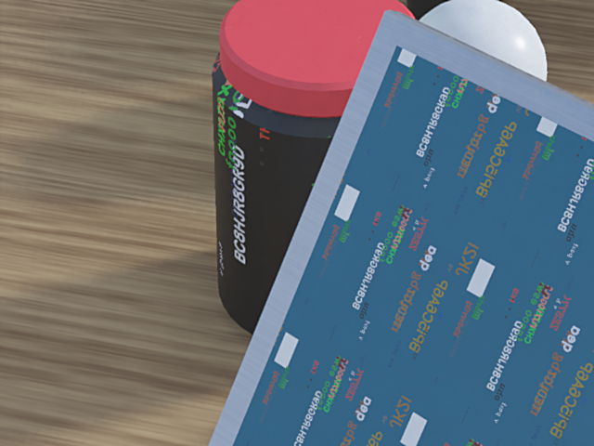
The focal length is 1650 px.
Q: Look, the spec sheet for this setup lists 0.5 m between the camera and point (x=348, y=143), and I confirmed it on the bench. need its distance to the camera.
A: 0.5 m
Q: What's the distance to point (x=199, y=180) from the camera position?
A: 0.708 m
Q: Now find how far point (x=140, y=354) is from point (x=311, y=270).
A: 0.141 m
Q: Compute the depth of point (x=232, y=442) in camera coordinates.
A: 0.523 m
